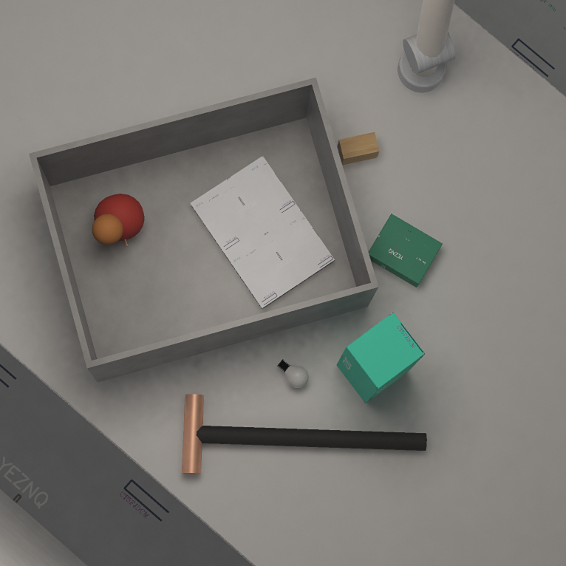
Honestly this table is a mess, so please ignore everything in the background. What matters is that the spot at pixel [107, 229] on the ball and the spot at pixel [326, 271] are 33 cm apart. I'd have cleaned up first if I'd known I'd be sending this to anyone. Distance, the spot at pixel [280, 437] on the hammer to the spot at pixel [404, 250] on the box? 32 cm
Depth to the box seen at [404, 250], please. 232 cm
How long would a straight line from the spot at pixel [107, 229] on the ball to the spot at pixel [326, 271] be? 33 cm
